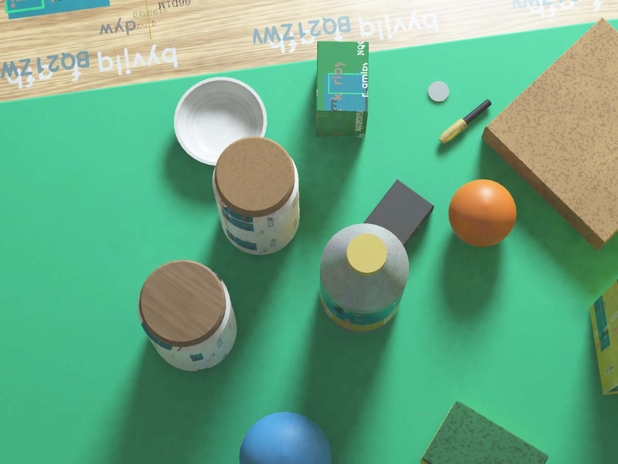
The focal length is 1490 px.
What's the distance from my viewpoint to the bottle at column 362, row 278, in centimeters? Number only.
112.7

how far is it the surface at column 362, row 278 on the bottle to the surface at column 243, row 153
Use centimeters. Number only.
13.4

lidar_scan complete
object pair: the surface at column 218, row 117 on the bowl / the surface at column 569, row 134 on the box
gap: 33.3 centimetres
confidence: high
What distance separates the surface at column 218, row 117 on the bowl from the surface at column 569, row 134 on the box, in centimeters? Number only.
33.3

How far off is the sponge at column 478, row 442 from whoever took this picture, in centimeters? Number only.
132.5

